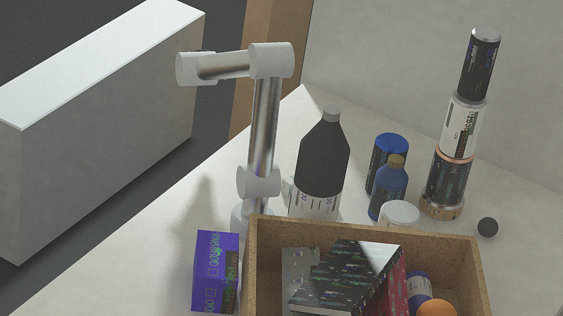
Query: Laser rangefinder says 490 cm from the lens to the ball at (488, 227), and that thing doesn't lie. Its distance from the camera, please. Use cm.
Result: 490 cm.
